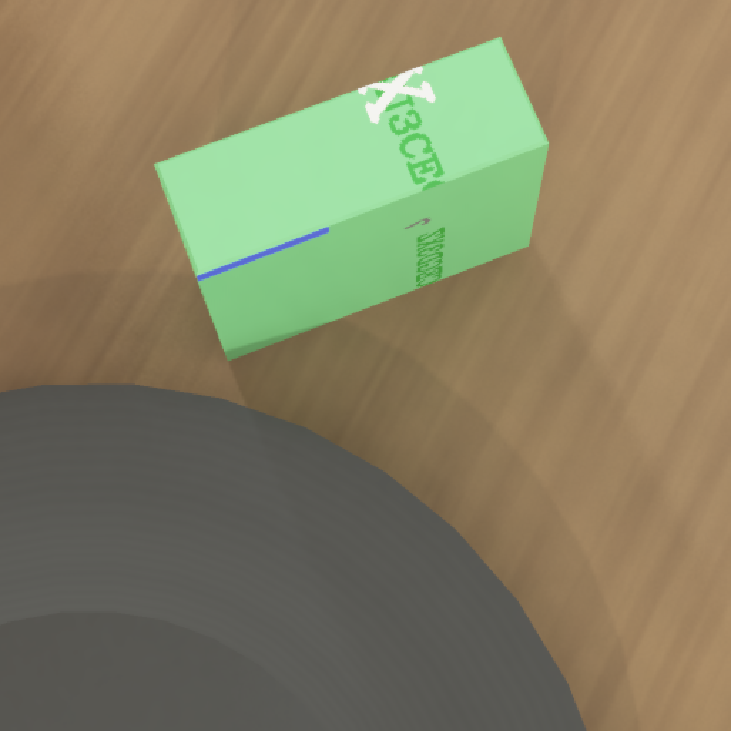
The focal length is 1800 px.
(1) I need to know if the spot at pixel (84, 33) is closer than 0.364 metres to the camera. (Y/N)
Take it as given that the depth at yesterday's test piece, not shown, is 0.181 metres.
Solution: N
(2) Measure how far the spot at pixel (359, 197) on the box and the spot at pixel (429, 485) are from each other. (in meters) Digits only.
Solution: 0.091
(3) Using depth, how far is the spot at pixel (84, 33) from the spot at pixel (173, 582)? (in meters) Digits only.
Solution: 0.154
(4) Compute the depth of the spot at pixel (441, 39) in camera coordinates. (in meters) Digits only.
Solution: 0.489
